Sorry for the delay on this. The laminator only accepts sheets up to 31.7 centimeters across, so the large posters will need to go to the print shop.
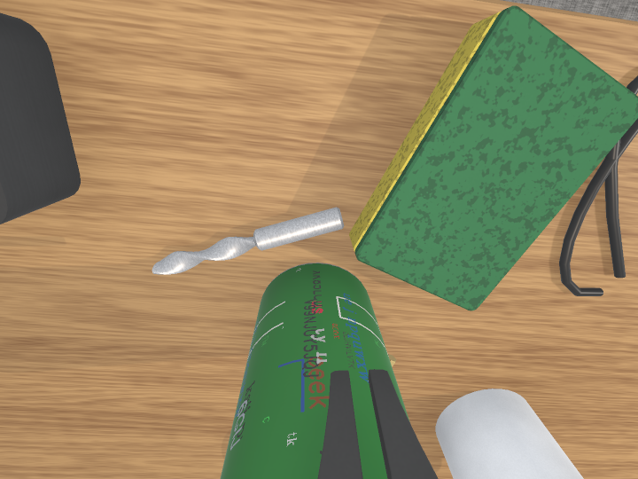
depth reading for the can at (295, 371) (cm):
10.4
